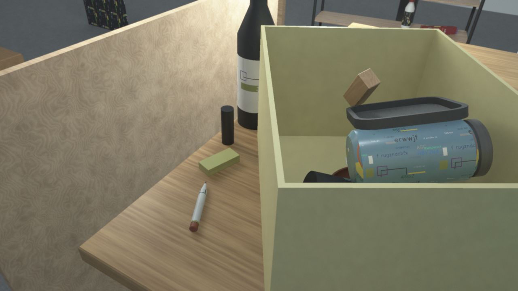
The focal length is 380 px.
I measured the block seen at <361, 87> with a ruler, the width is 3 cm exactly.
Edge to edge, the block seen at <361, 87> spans 3 cm.
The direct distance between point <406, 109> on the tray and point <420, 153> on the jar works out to 11.8 cm.
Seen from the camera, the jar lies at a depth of 40.8 cm.
